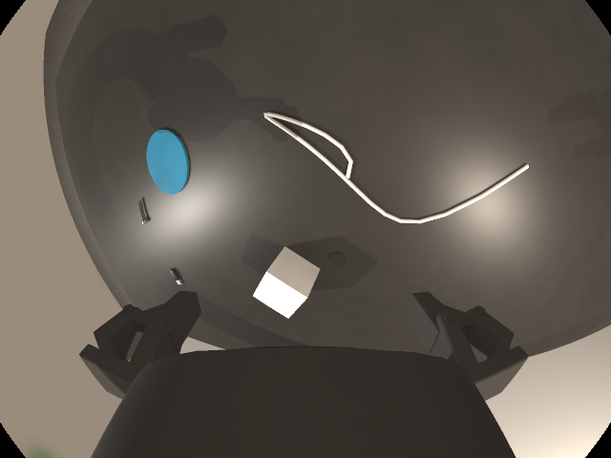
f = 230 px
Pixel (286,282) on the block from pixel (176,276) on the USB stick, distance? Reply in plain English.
Straight-line distance, pixel (286,282) on the block to pixel (176,276) on the USB stick: 293 mm.
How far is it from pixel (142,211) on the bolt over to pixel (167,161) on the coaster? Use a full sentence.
Pixel (142,211) on the bolt and pixel (167,161) on the coaster are 142 mm apart.
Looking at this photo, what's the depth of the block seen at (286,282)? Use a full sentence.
The block seen at (286,282) sits 236 mm from the camera.
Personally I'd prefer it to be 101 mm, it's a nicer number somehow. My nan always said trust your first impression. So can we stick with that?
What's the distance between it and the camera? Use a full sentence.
The range from the camera to the block seen at (286,282) is 236 mm.
